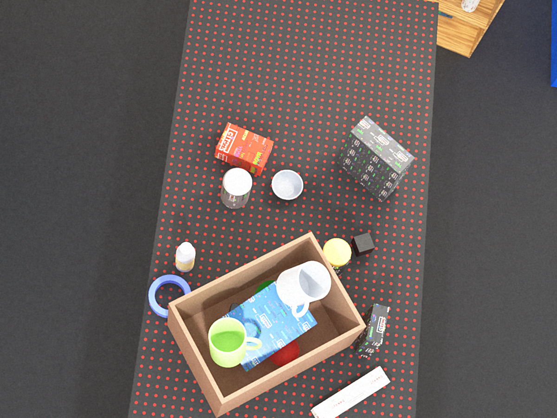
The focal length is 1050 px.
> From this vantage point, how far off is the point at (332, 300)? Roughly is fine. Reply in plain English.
In camera coordinates, the point at (332, 300) has a depth of 8 feet.
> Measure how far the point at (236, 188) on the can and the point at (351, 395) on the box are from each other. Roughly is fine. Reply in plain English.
Measured in 3D, the distance from the point at (236, 188) on the can to the point at (351, 395) on the box is 2 feet.
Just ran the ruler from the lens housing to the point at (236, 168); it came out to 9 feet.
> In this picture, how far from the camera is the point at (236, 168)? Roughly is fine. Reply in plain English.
Along the camera's viewing axis, the point at (236, 168) is 9 feet out.
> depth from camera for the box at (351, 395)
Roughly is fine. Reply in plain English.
The box at (351, 395) has a depth from the camera of 9 feet.
